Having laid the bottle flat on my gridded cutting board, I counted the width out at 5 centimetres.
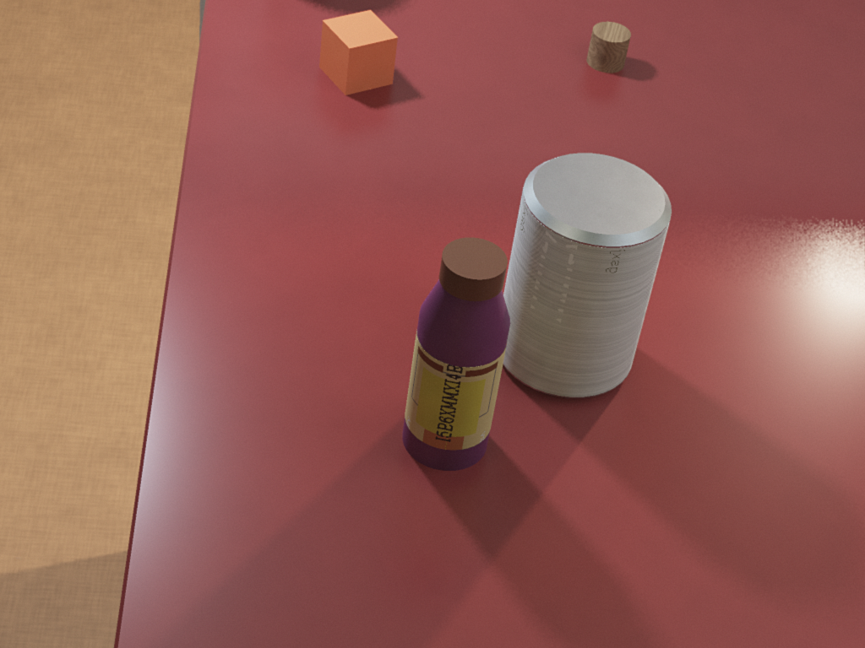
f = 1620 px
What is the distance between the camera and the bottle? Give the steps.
Actual span = 5.0 cm (from the question)
Edges: (415, 346), (503, 362)
Span in the image = sqrt((503 - 415)**2 + (362 - 346)**2) = 89 px
Distance from the camera = focal length * actual span / span in the image = 1620 * 5.0 / 89 = 91.0 cm
